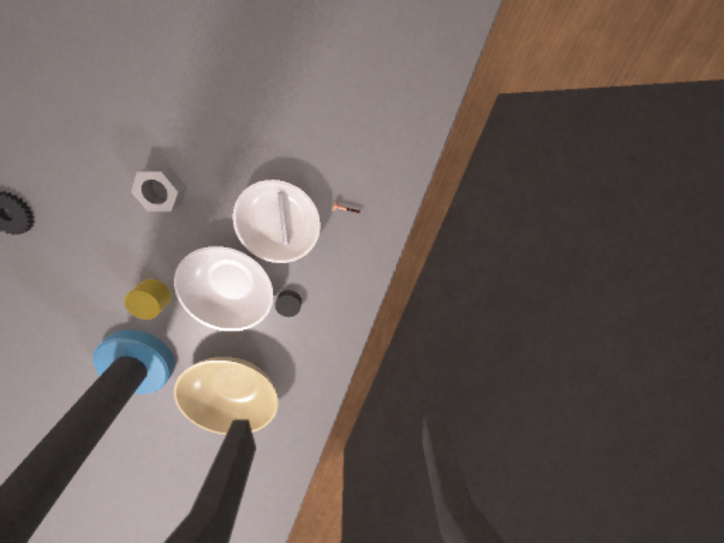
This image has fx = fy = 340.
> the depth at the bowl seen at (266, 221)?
0.358 metres
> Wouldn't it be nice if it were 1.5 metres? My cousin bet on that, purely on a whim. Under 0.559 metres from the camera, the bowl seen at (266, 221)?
yes
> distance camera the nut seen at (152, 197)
0.338 metres
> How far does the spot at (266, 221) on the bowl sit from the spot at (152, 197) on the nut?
0.112 metres
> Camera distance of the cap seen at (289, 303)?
0.394 metres
